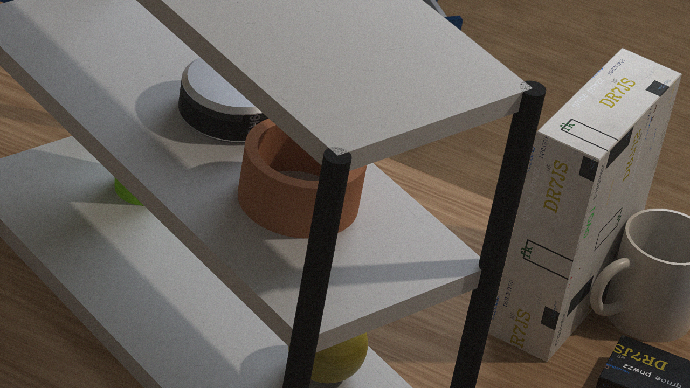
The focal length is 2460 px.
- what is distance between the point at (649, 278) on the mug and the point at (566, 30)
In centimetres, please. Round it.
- 219 cm
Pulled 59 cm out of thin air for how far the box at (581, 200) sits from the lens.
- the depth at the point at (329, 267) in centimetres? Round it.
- 173 cm
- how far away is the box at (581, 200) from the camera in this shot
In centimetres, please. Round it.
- 199 cm
